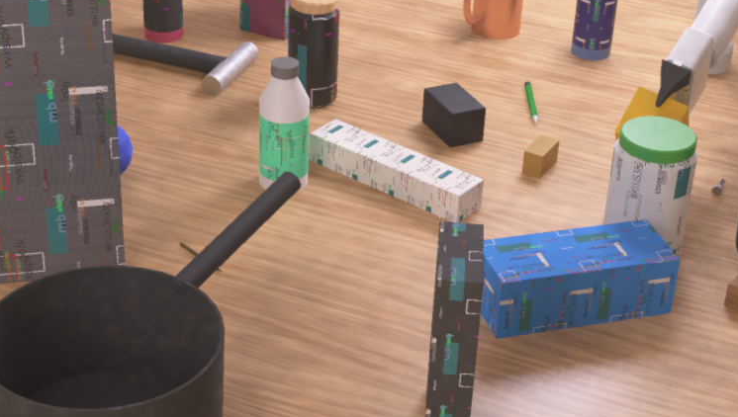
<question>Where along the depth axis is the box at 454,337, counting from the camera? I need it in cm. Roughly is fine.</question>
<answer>The box at 454,337 sits 119 centimetres from the camera.</answer>
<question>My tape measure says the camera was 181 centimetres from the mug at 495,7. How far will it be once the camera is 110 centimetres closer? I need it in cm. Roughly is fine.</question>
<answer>Going by the figure you gave, it's 71 centimetres.</answer>
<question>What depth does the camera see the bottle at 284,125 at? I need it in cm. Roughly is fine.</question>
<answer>The distance from the camera to the bottle at 284,125 is 145 centimetres.</answer>
